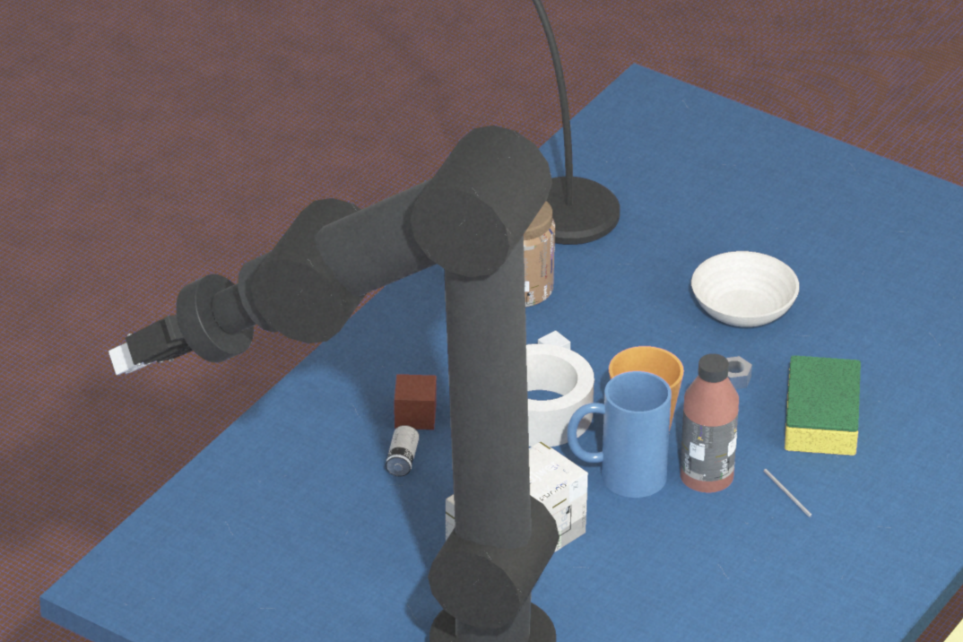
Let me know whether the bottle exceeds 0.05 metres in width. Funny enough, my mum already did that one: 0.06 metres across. Yep.
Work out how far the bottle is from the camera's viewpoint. It's 4.31 metres away.
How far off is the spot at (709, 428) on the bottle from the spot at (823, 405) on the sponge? I get 0.18 metres.
